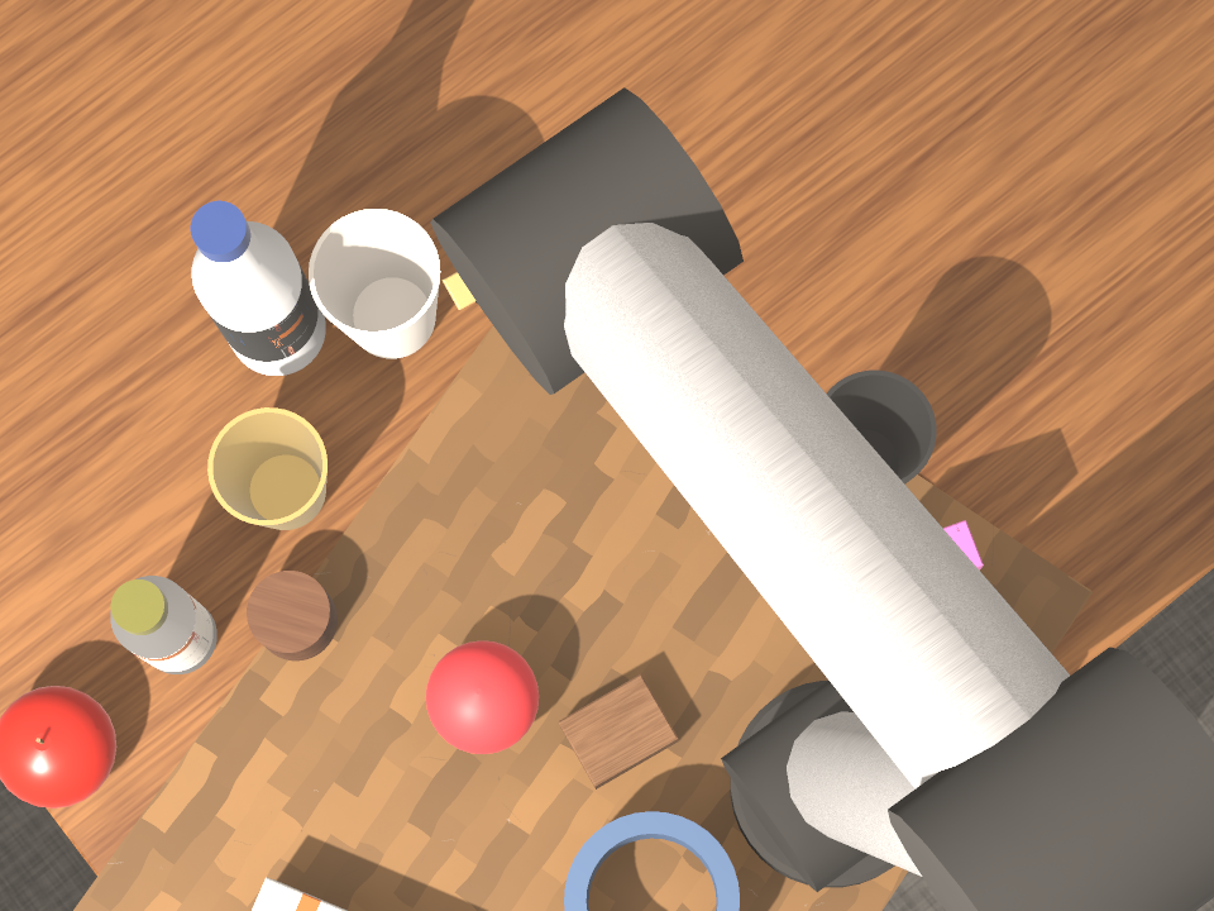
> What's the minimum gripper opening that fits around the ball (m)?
about 0.06 meters
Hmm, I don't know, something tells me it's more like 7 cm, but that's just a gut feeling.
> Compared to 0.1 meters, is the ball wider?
nope
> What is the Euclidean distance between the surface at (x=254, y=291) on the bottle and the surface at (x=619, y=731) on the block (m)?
about 0.34 meters
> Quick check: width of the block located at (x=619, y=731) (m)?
about 0.06 meters
